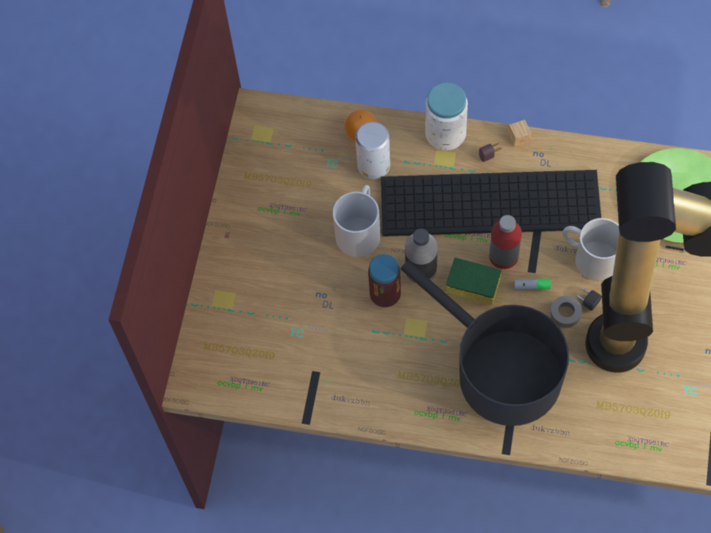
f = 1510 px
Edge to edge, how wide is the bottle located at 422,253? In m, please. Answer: approximately 0.06m
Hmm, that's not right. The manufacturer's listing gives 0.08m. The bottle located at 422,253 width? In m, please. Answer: 0.08m
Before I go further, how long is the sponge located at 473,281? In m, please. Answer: approximately 0.13m
